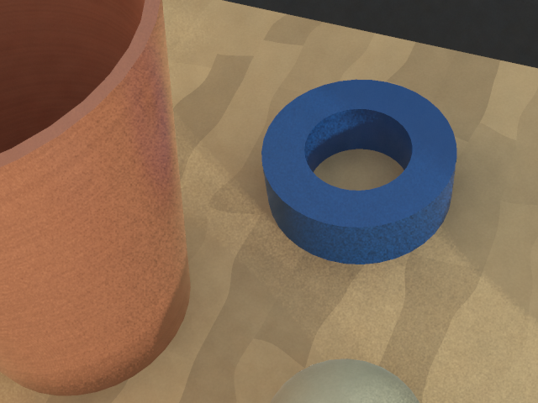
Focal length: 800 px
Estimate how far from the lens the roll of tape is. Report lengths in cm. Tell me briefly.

22.5cm from the camera.

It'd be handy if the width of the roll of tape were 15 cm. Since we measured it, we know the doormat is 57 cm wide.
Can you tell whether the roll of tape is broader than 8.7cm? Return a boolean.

False

